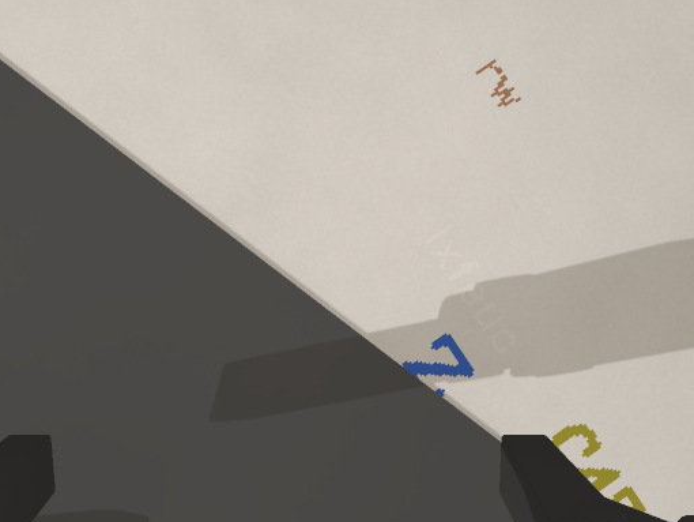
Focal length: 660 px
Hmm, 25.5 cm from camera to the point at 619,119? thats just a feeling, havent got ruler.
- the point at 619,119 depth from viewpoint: 14.6 cm
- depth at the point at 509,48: 14.3 cm
